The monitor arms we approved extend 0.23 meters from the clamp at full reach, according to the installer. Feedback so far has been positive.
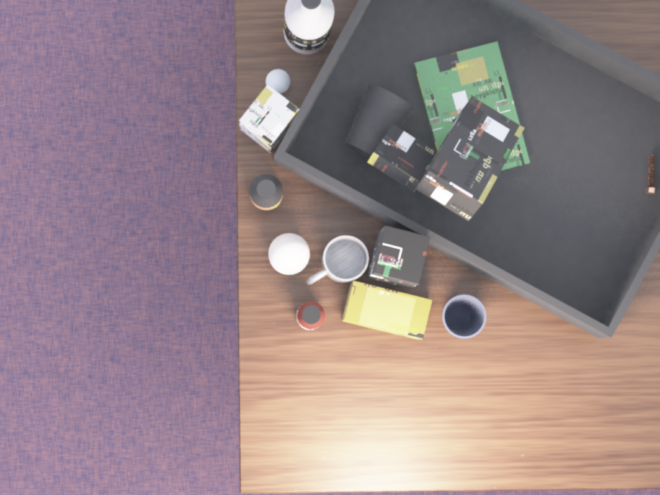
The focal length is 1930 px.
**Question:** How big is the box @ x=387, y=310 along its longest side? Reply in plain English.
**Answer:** Somewhere around 0.13 meters.

